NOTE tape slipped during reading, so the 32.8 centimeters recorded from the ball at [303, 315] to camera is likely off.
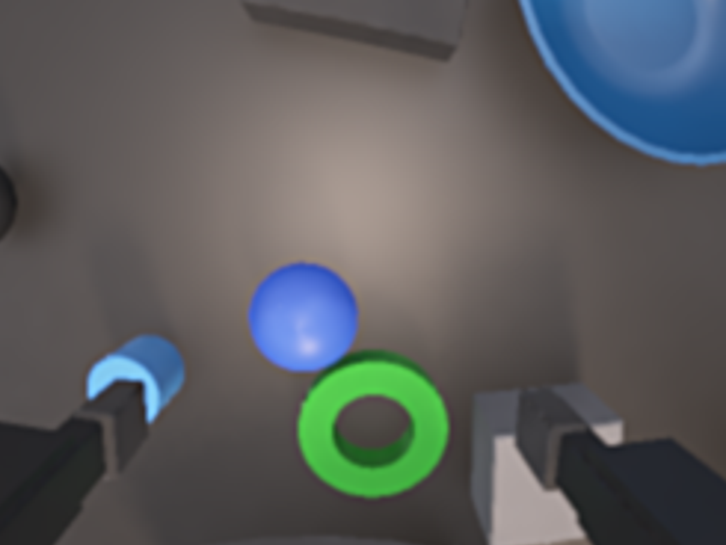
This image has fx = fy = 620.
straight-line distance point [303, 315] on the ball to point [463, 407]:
8.8 centimeters
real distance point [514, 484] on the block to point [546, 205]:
10.9 centimeters
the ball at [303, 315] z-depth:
20.9 centimeters
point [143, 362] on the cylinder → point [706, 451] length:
25.2 centimeters
